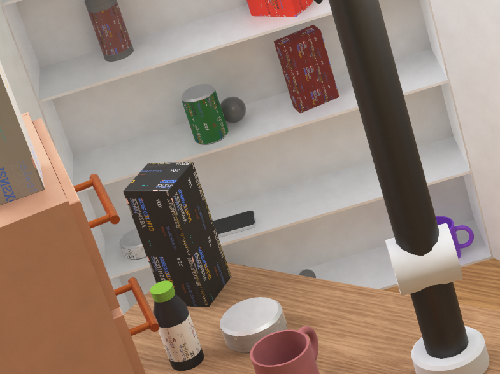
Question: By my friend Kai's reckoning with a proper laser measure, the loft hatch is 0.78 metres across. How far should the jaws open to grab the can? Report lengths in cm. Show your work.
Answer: Distance ≈ 212.1 cm
Endpoints: (225, 339), (280, 304)
Apparent size = √((280 - 225)² + (339 - 304)²) = 65 px
Focal length ≈ 1620 px
True size = distance · apparent size / focal length = 212.1 · 65 / 1620 = 8.5 cm
